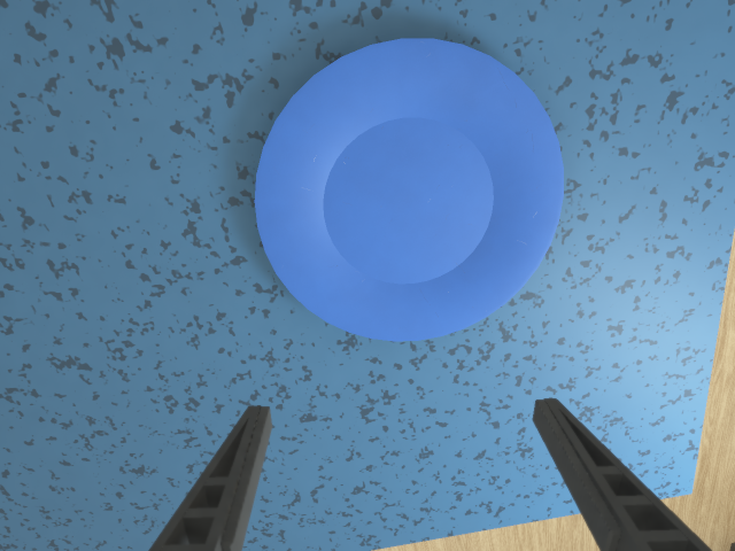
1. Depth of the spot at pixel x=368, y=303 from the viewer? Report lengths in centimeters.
34.3
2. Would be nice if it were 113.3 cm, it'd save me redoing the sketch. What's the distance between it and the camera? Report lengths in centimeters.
34.3
